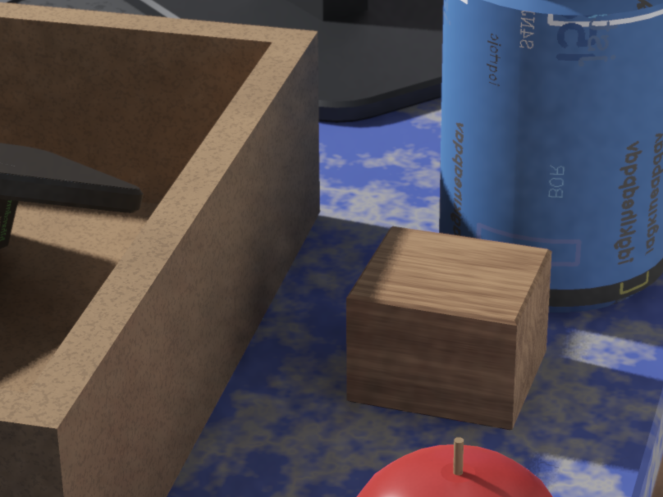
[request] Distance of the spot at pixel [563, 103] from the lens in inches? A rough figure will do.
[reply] 24
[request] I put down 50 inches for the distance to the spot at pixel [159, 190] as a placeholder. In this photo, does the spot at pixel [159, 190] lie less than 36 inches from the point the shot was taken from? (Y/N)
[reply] Y
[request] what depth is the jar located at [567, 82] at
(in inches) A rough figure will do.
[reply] 24
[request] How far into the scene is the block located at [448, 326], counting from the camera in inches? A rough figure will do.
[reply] 23
